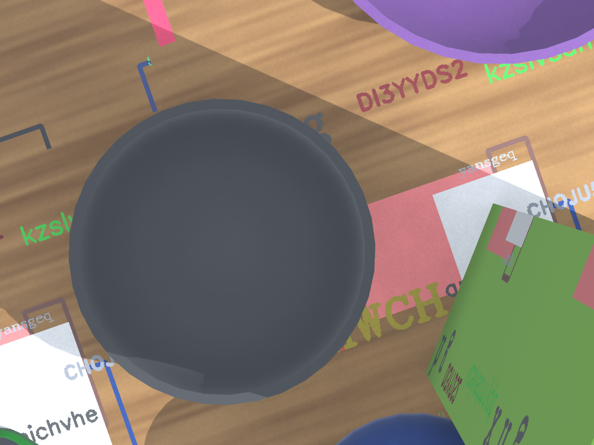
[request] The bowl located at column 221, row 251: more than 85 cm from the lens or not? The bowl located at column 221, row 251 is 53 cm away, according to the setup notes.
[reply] no
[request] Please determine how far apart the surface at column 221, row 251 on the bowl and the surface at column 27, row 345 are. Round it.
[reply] 6 cm
